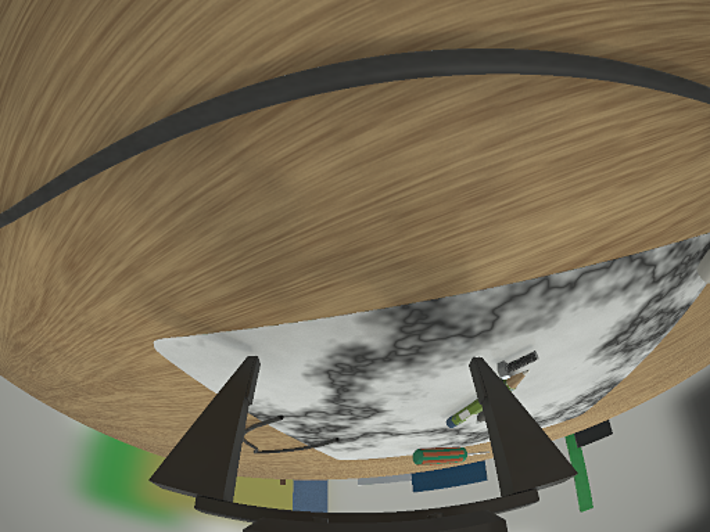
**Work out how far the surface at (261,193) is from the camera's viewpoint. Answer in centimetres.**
around 8.1 cm

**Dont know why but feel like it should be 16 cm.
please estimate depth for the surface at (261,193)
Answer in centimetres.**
around 8.1 cm

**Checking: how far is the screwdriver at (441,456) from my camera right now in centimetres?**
around 33.6 cm

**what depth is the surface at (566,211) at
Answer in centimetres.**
around 8.5 cm

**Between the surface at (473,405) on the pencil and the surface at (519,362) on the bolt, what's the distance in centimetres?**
around 7.1 cm

